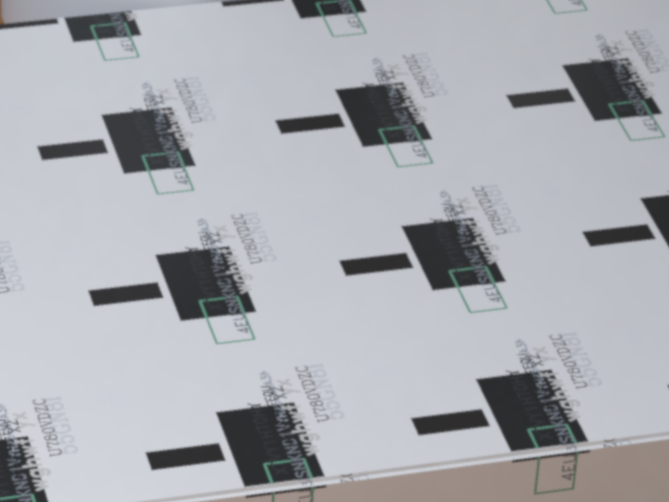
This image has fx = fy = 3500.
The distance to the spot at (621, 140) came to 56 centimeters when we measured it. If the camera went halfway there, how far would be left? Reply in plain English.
Going by the figure you gave, it's 28 centimeters.
